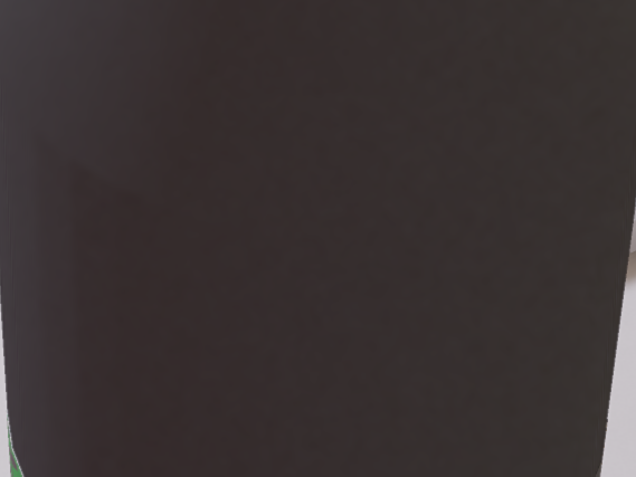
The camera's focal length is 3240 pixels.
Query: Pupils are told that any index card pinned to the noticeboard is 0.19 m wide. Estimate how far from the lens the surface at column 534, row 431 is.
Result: That's 0.43 m.
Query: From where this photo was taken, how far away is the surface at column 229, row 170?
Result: About 0.39 m from the camera.
